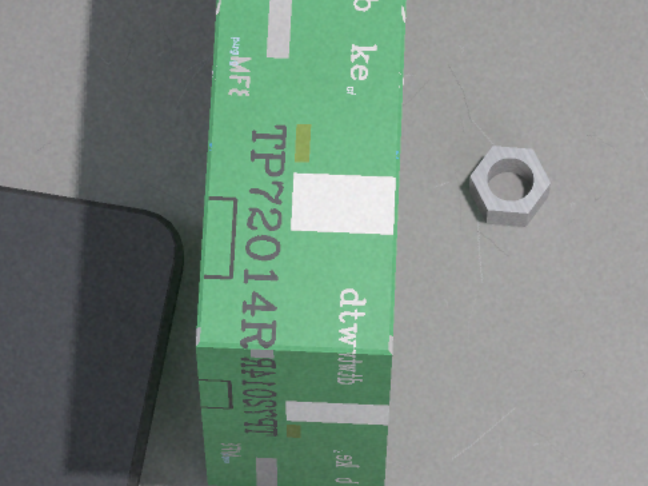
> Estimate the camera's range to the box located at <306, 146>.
About 29 inches
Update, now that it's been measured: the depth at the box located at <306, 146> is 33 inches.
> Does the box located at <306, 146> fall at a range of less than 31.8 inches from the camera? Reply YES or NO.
NO
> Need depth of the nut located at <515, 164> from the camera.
About 37.2 inches
